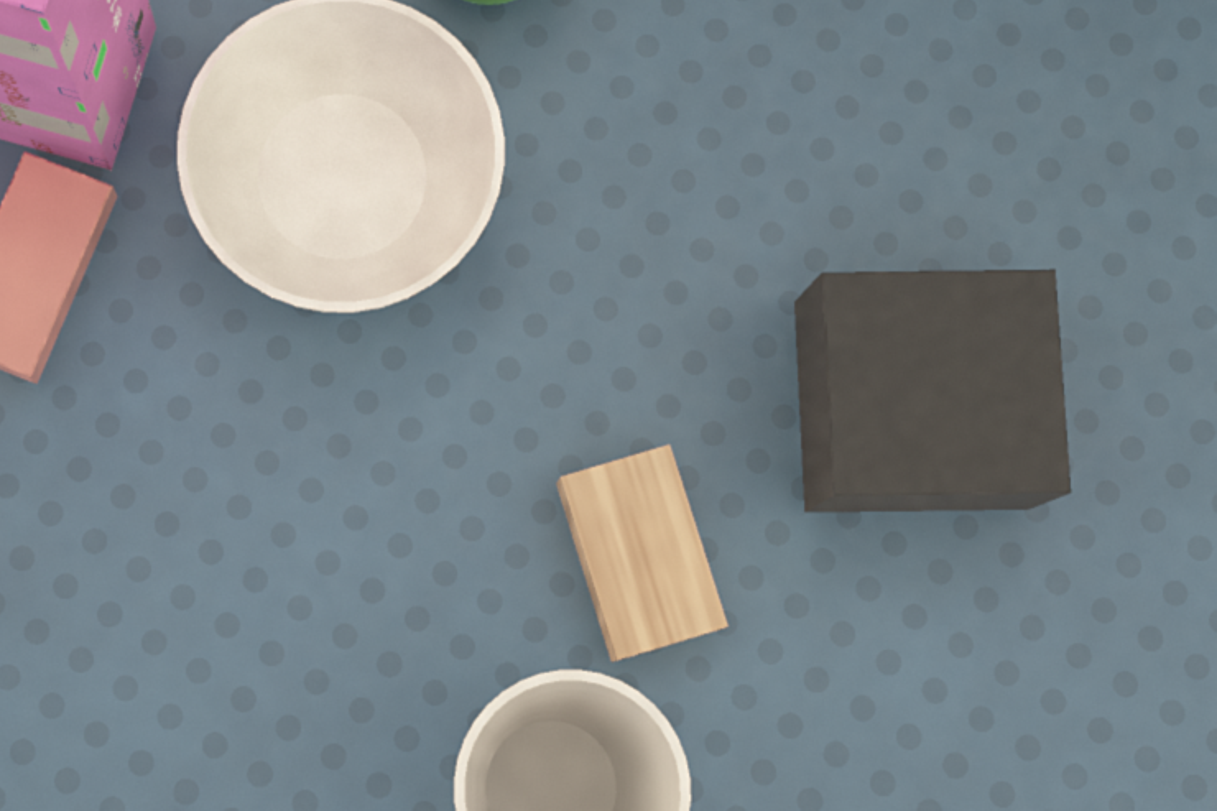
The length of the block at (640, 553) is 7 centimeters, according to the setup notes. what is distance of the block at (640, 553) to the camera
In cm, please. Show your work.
Physical size ~ 7.0 cm (from the question)
Opposite edges: (613, 462), (669, 643)
Size in the image = sqrt((669 - 613)**2 + (643 - 462)**2) = 189 px
Focal length ~ 2630 px
Depth = focal length * physical size / size in the image = 2630 * 7.0 / 189 = 97.4 cm
